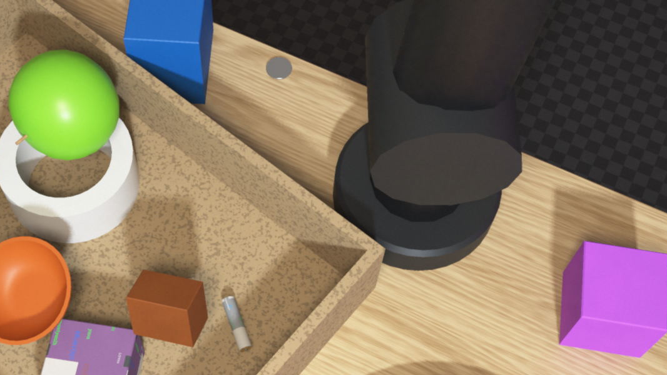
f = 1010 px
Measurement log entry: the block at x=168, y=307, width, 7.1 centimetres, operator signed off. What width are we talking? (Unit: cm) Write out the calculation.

Actual size ≈ 7.1 cm (from the question)
Answer: 7.1 cm
